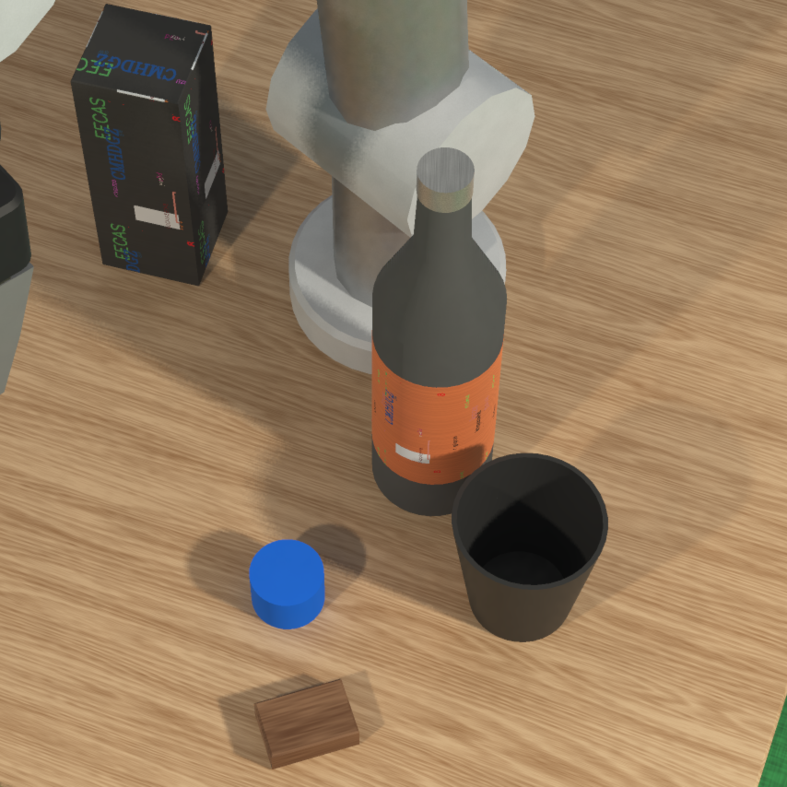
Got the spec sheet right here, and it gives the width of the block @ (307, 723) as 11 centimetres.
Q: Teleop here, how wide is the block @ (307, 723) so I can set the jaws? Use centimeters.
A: 11 centimetres
